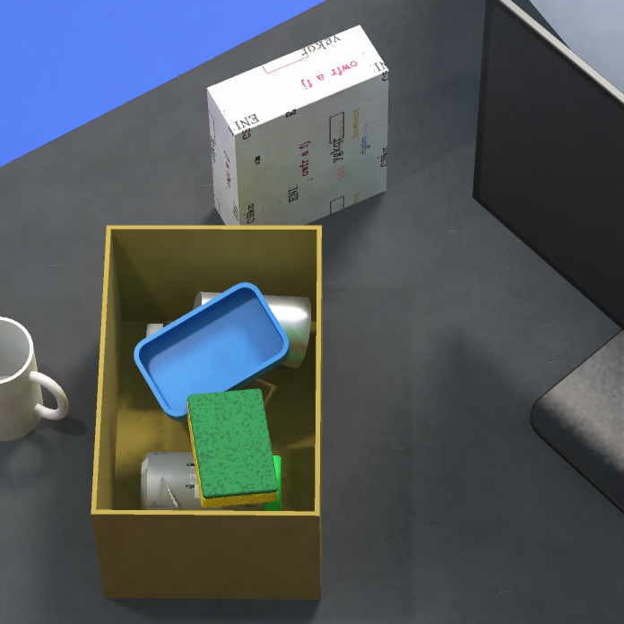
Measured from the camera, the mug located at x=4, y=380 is 2.71 meters away.
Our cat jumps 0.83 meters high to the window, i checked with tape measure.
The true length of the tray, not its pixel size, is 0.13 meters.
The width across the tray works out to 0.08 meters.
